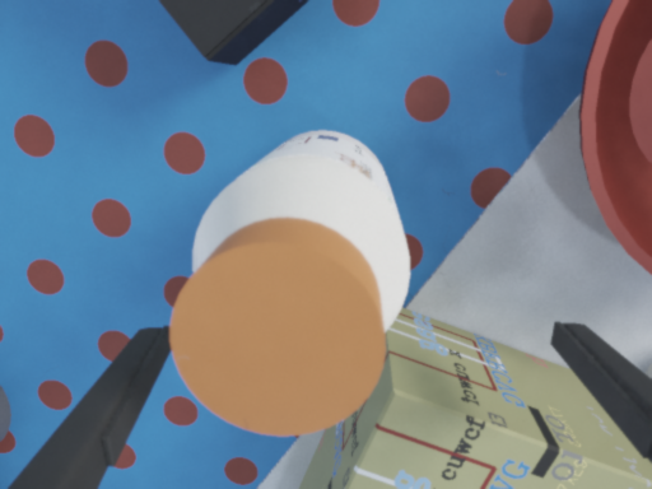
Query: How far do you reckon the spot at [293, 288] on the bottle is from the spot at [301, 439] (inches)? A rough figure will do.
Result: About 5 inches
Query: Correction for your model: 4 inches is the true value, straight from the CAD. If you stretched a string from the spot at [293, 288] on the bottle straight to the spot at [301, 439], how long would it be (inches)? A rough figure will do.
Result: 4 inches
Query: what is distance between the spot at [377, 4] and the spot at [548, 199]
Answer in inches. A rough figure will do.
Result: About 2 inches
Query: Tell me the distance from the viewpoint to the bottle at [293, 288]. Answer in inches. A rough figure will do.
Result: About 2 inches
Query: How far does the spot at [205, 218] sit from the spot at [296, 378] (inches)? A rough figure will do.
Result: About 1 inch
